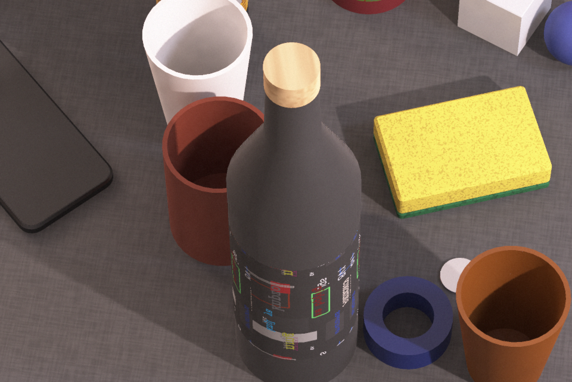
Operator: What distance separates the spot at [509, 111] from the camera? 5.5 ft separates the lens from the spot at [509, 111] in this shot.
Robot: The depth is 5.5 ft.
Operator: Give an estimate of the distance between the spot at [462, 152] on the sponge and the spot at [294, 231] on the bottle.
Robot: It comes to 0.8 ft.
